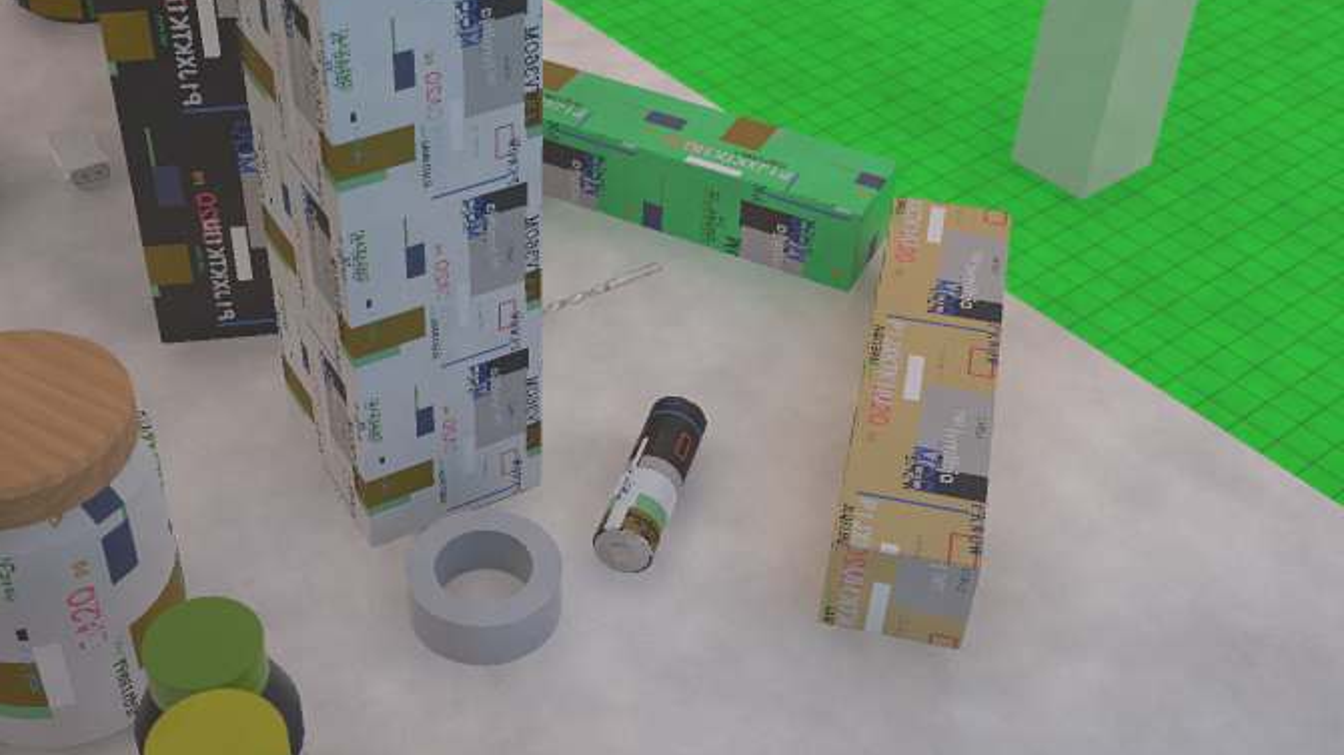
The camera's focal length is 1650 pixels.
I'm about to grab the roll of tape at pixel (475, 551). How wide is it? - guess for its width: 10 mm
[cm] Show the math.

Depth ~ 52.4 cm
Endpoints: (407, 586), (561, 586)
Apparent span = 561 - 407 = 154 px
Real span = depth * apparent span / focal length = 52.4 * 154 / 1650 = 4.9 cm
